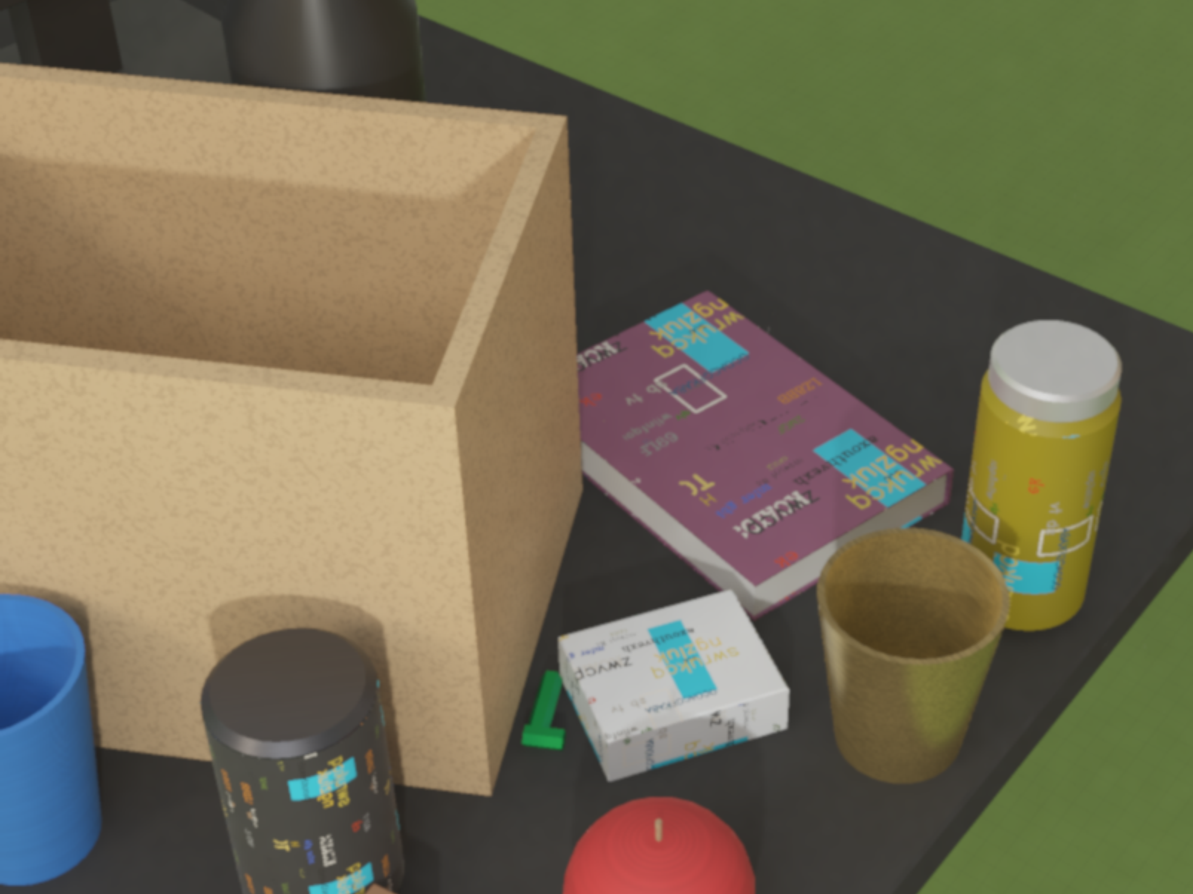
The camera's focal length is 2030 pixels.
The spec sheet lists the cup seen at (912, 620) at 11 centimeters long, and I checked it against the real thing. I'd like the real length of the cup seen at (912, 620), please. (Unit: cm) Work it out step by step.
Real span: about 11.0 cm, as given
So the length is 11.0 cm.
